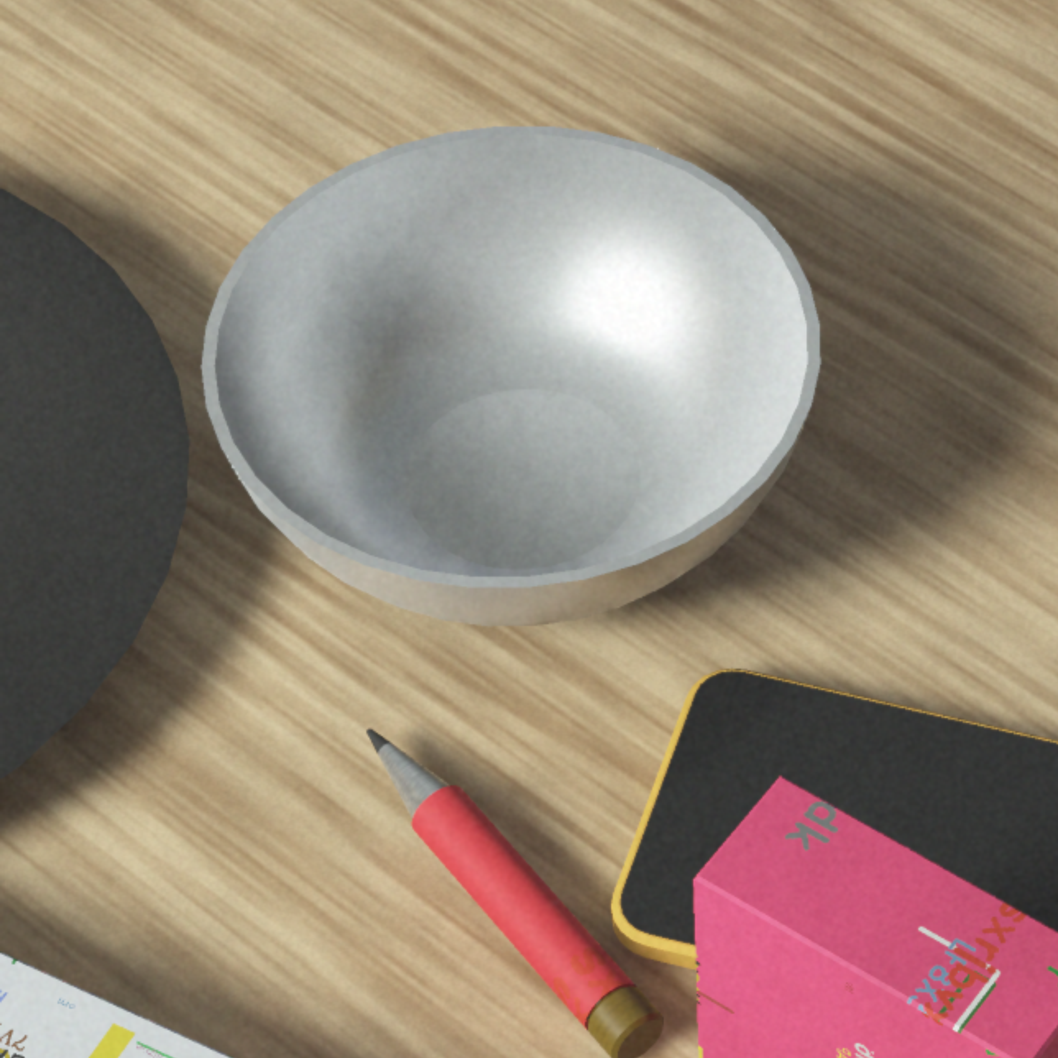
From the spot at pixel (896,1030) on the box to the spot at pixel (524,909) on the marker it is 12.1 centimetres.
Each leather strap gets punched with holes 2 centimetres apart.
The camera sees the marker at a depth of 83.1 centimetres.
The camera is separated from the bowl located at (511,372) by 93.9 centimetres.
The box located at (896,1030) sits 74 centimetres from the camera.
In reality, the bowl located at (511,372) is 14 centimetres wide.
